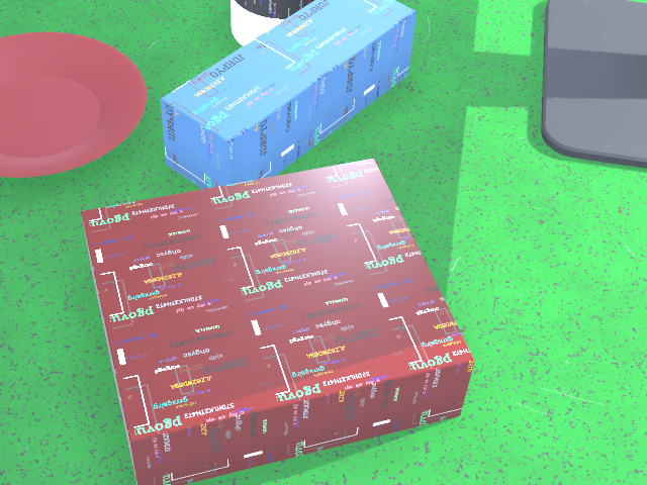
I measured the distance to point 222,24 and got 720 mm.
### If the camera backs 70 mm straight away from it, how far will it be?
790 mm

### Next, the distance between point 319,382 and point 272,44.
245 mm

